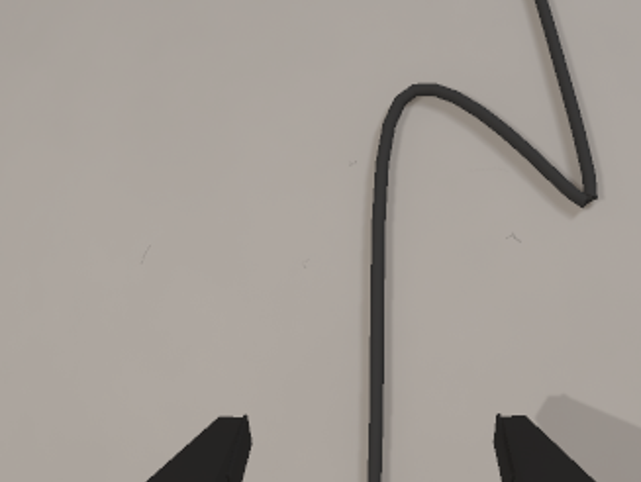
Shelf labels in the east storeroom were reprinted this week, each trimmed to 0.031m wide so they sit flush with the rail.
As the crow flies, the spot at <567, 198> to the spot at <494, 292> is 0.048m.
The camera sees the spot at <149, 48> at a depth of 0.311m.
